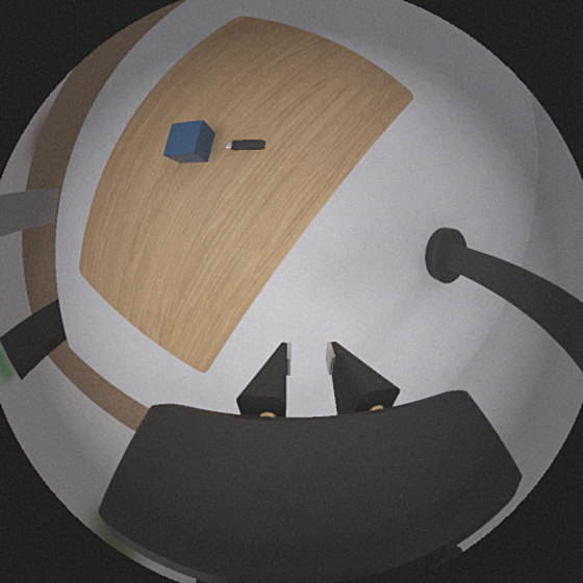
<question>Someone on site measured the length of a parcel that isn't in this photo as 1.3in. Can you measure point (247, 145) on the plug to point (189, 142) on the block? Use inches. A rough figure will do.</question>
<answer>3</answer>
